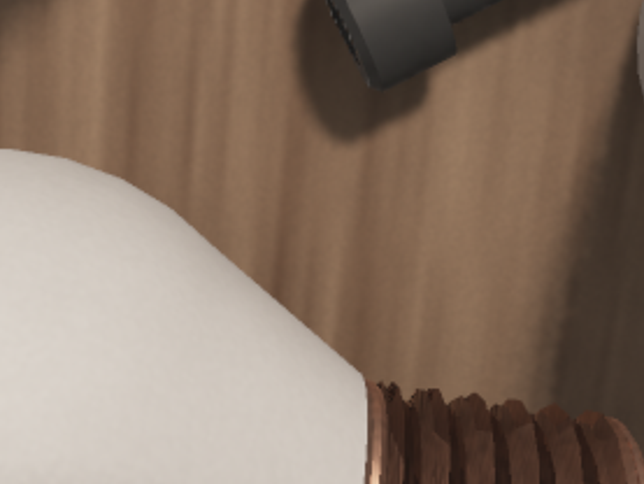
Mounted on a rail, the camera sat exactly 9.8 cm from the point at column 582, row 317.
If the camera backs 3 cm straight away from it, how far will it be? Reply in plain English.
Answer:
That comes to 12.8 cm.
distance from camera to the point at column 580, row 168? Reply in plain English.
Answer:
Depth: 9.5 cm.
